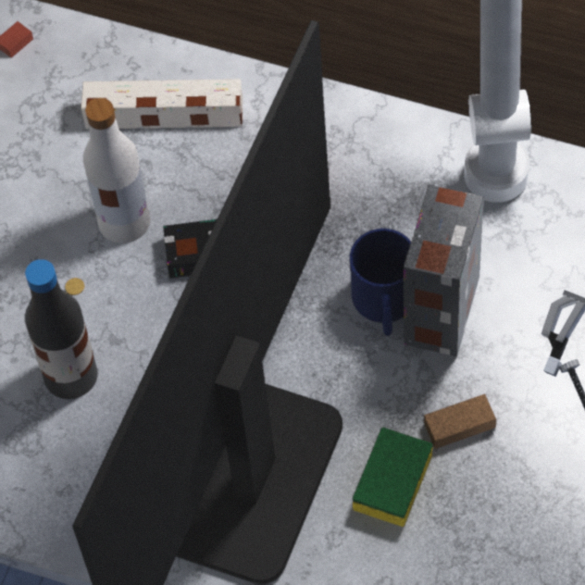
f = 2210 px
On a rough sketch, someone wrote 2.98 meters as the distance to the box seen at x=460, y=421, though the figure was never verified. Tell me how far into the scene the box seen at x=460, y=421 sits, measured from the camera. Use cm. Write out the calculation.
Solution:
Actual size ~ 7.4 cm
Endpoints: (428, 432), (491, 410)
Size in pixels = sqrt((491 - 428)**2 + (432 - 410)**2) = 67 px
Depth = focal length * actual size / size in pixels = 2210 * 7.4 / 67 = 244.1 cm
